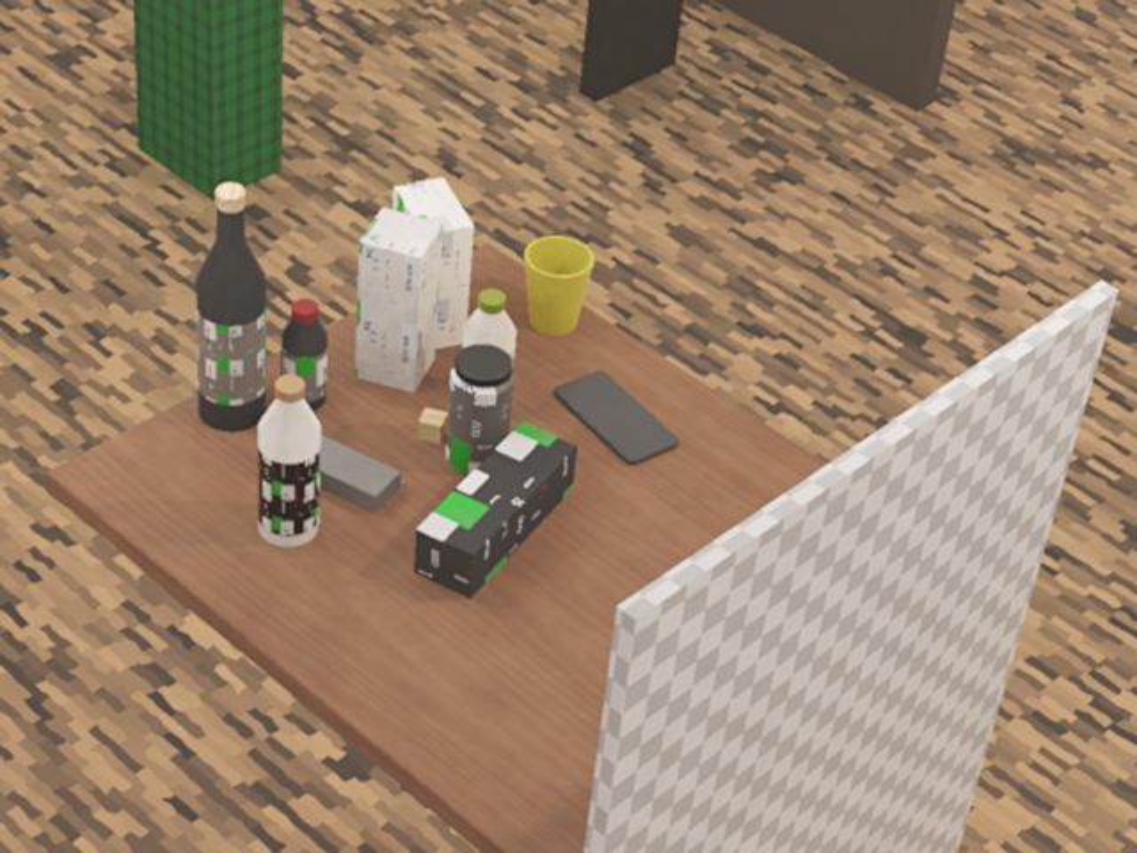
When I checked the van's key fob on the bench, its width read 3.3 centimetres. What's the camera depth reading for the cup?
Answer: 283 centimetres.
